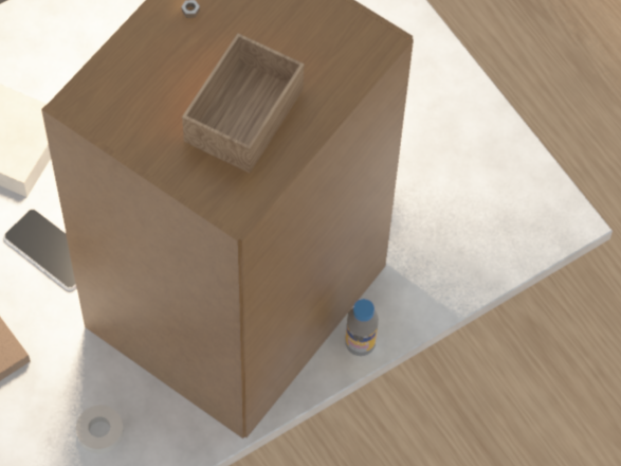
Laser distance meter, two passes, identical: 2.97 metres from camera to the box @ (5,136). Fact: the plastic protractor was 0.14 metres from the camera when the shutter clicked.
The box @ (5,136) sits 2.97 metres from the camera.
